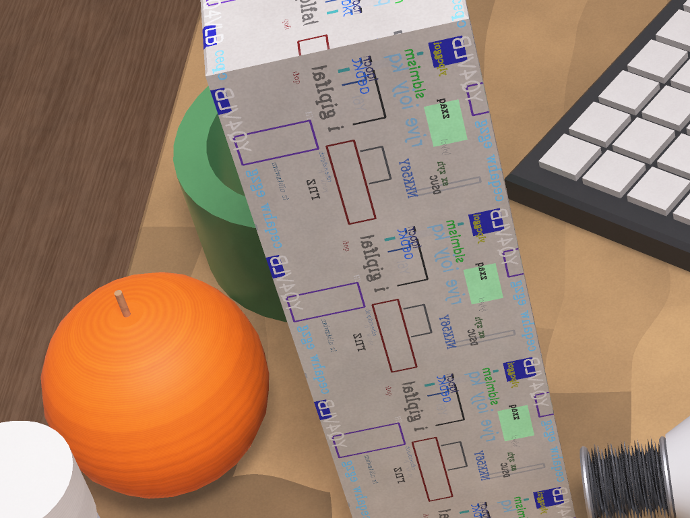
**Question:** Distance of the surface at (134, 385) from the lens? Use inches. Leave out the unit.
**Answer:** 26.5

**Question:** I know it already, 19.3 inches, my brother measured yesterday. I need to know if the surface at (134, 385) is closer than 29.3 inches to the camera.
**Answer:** yes

